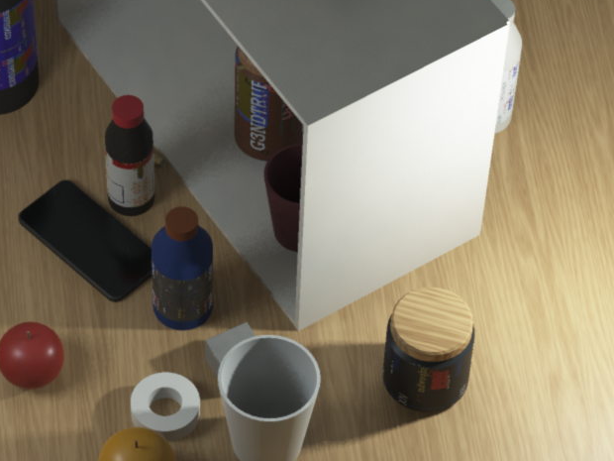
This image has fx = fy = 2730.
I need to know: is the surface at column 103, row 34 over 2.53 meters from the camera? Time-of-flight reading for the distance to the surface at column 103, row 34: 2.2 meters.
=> no
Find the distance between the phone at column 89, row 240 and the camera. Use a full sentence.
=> In camera coordinates, the phone at column 89, row 240 has a depth of 2.08 meters.
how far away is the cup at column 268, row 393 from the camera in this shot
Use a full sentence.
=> Along the camera's viewing axis, the cup at column 268, row 393 is 1.98 meters out.
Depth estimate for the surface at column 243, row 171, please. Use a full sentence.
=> Measured from the camera, the surface at column 243, row 171 is 2.12 meters away.
